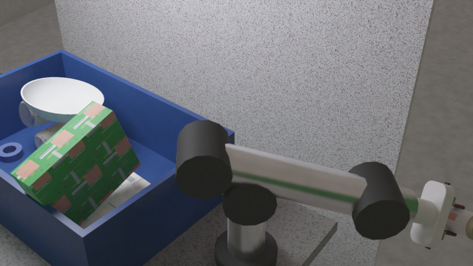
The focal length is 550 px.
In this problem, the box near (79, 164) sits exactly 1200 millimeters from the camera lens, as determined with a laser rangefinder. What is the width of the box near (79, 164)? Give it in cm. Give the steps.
Depth ≈ 120.0 cm, as given
Opposite edges: (40, 203), (123, 130)
Apparent size = sqrt((123 - 40)^2 + (203 - 130)^2) = 111 px
Physical size = depth * apparent size / focal length = 120.0 * 111 / 550 = 24.2 cm
